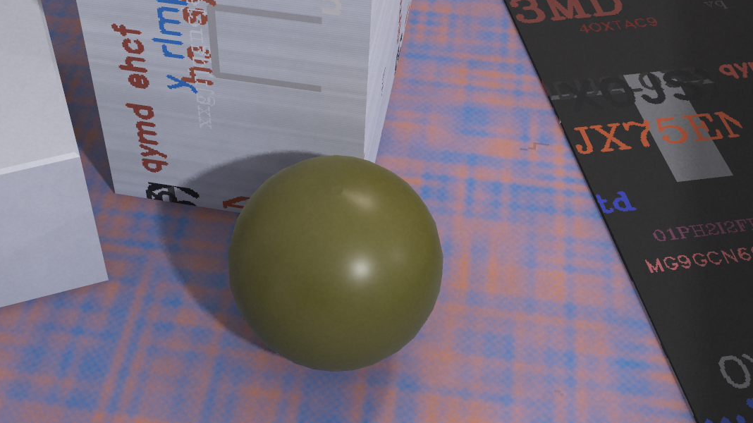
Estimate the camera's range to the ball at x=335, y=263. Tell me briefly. Measured from the camera, the ball at x=335, y=263 is 187 mm away.
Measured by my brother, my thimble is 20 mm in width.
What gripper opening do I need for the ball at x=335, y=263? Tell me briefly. The width of the ball at x=335, y=263 is 41 mm.
